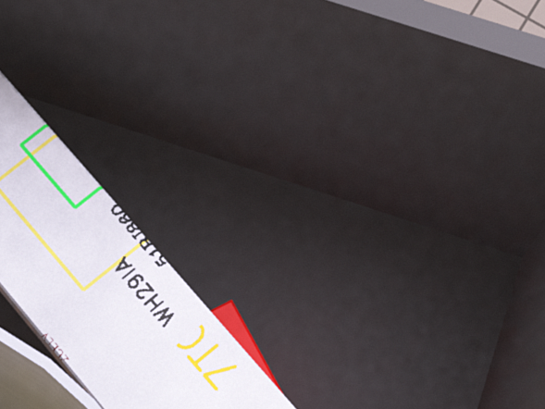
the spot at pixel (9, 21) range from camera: 0.557 m.
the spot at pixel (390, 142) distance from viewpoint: 0.548 m.
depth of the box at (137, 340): 0.511 m.
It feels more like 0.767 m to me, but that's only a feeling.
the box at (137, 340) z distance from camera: 0.511 m.
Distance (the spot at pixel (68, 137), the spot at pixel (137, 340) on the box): 0.137 m.
